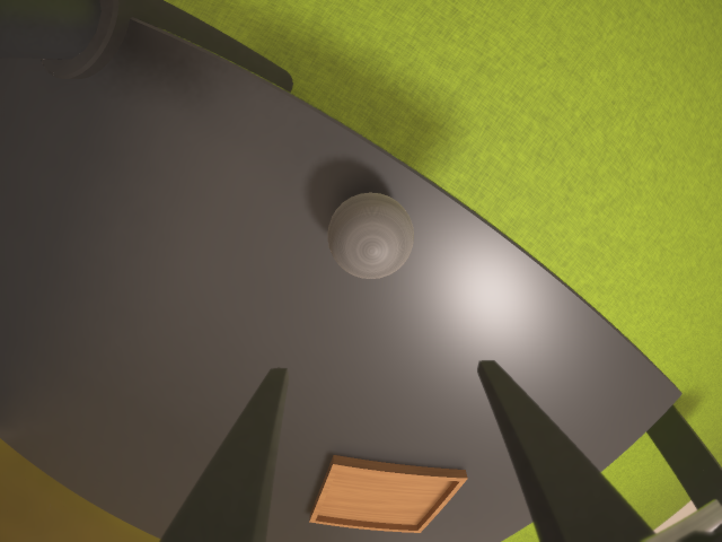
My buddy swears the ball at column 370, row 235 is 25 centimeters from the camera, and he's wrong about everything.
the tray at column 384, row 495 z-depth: 39 centimeters
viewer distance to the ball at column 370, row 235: 20 centimeters
